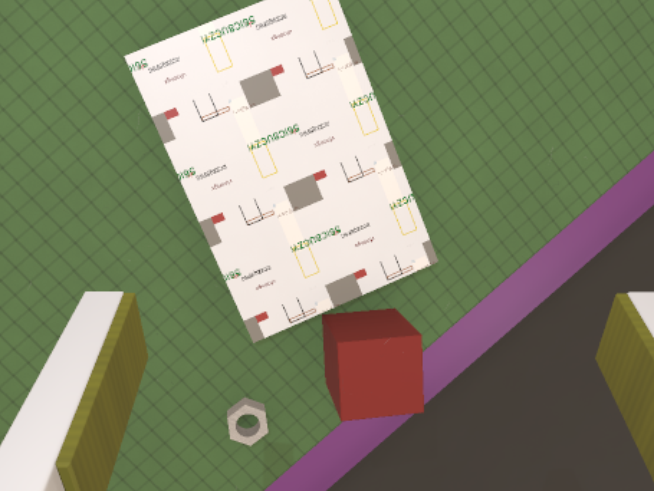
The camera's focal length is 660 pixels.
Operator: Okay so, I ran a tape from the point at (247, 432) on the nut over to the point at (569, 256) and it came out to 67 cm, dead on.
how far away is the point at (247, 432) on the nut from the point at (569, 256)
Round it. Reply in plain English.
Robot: A straight line from the point at (247, 432) on the nut to the point at (569, 256) would be 67 cm long.
